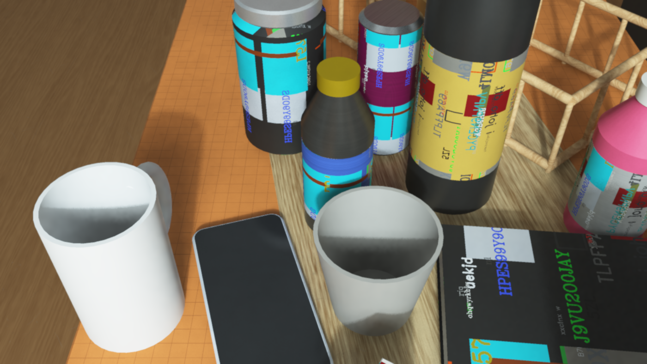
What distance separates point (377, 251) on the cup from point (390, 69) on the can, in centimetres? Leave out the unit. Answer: 15
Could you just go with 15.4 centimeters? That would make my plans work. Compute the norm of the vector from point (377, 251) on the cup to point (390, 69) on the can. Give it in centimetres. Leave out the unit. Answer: 15
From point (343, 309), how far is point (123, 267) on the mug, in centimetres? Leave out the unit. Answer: 14.8
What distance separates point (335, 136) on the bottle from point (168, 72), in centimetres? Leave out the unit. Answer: 31.6
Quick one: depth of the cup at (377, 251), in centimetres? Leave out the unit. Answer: 46.9
